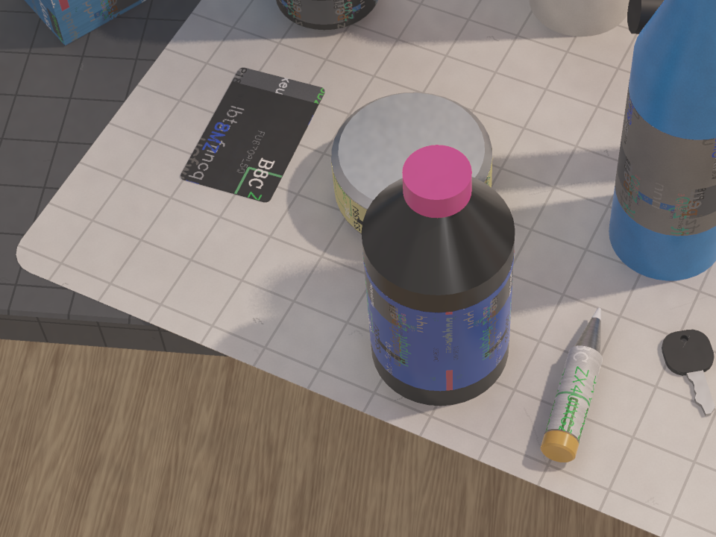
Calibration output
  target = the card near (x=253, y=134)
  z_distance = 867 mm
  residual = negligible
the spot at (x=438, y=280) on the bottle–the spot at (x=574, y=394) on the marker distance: 109 mm
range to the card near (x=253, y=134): 867 mm
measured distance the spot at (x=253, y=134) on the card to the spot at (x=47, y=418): 704 mm
